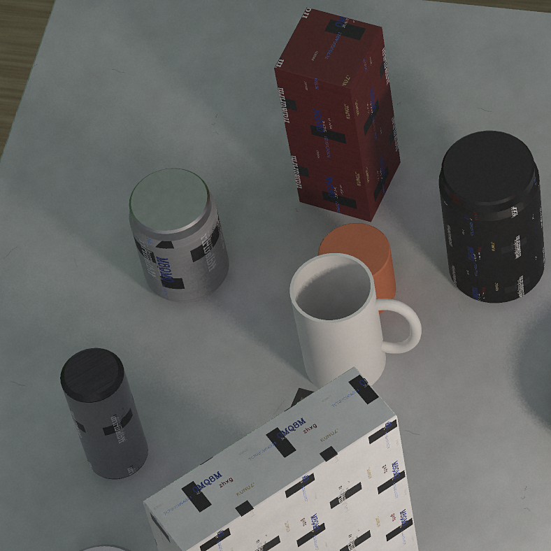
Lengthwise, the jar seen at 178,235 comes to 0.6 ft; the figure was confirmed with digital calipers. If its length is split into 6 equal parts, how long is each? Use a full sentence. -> It works out to 0.1 ft.
